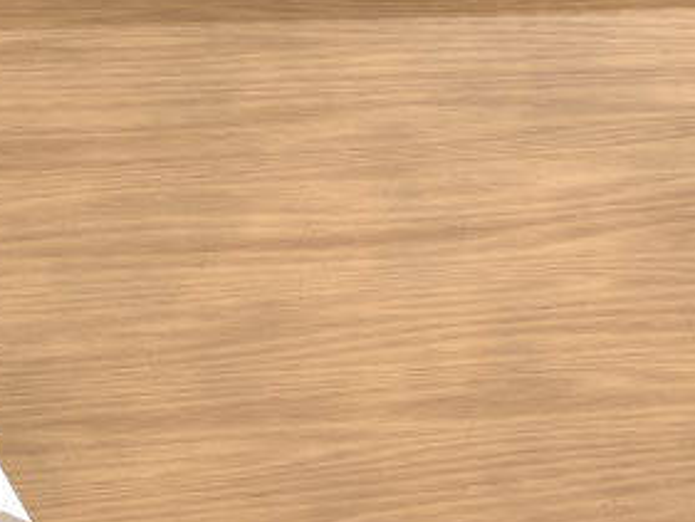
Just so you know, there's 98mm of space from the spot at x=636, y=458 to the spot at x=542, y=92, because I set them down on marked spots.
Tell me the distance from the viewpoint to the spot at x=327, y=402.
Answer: The camera is separated from the spot at x=327, y=402 by 203mm.
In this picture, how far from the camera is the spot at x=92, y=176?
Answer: Along the camera's viewing axis, the spot at x=92, y=176 is 223mm out.
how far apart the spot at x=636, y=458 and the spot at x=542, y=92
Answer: The Euclidean distance from the spot at x=636, y=458 to the spot at x=542, y=92 measures 98mm.
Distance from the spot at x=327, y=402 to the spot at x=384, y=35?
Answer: The straight-line distance between the spot at x=384, y=35 and the spot at x=327, y=402 is 100mm.
